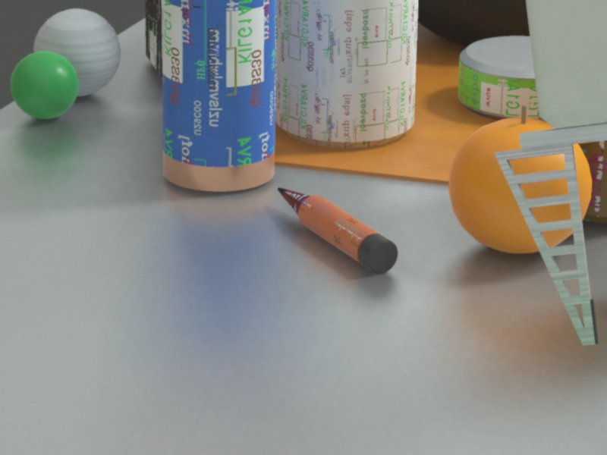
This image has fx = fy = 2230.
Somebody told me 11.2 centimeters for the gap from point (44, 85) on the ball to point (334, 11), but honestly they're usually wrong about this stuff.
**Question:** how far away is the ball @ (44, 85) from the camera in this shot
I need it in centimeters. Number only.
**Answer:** 139

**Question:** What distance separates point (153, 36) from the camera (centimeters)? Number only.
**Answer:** 150.6

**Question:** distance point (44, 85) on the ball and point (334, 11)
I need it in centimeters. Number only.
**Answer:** 19.4

